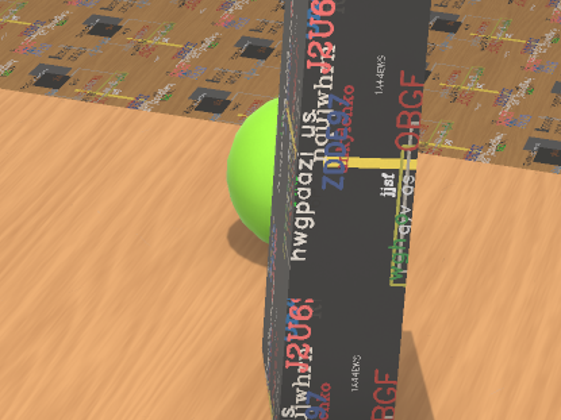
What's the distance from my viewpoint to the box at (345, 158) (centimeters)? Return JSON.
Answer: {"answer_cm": 80.1}
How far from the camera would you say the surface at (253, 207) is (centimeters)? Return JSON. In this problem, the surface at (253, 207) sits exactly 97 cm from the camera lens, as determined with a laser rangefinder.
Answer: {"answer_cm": 97}
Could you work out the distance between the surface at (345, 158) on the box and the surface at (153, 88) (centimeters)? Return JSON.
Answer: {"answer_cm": 212.5}
